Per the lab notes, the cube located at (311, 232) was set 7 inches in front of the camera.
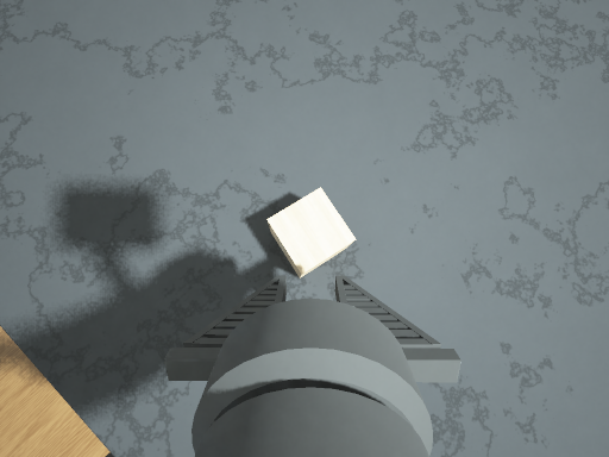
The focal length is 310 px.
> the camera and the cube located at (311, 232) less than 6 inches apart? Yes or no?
no
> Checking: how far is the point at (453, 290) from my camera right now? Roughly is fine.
8 inches
